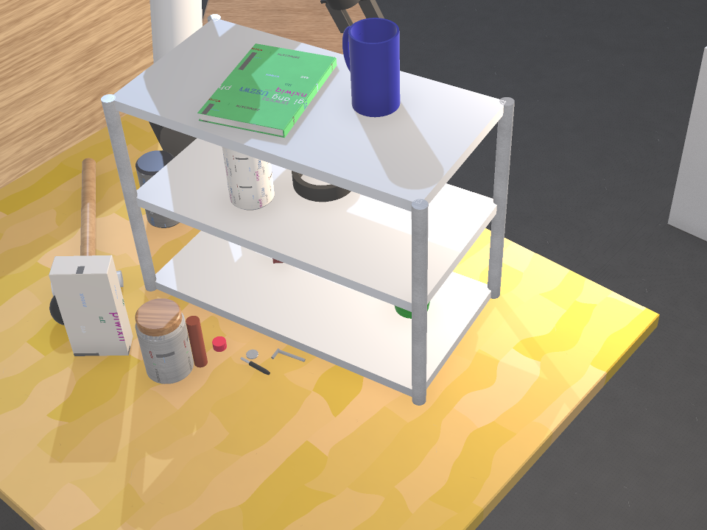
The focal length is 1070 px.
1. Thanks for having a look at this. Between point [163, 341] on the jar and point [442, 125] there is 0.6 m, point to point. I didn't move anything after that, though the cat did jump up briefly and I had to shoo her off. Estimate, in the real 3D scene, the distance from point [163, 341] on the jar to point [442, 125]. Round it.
0.6 m
